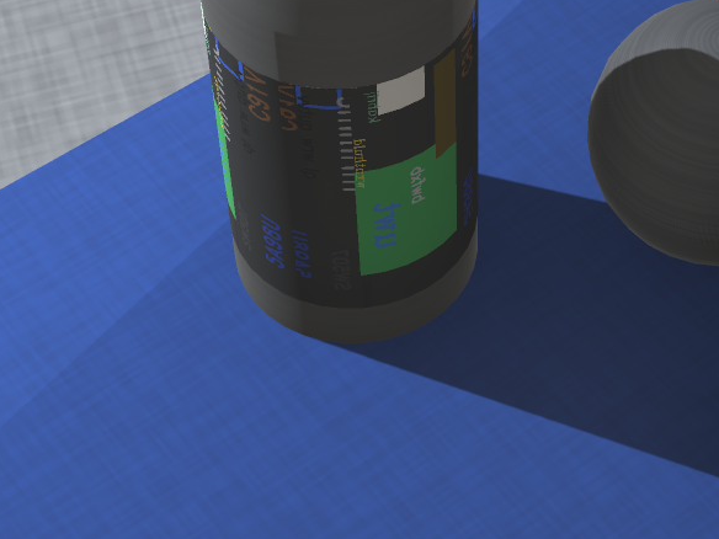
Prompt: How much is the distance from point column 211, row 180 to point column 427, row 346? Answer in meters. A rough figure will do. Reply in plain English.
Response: Approximately 0.08 metres.

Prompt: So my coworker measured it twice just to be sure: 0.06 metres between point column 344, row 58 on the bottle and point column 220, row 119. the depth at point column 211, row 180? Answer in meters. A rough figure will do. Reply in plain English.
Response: The camera is 0.69 metres from point column 211, row 180.

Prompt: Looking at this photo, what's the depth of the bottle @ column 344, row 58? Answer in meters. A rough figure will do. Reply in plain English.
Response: That's 0.56 metres.

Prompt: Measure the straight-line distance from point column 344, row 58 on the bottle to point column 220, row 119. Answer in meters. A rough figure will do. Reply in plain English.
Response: I get 0.06 metres.

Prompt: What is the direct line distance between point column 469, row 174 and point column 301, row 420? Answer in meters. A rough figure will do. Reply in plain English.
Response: It comes to 0.08 metres.

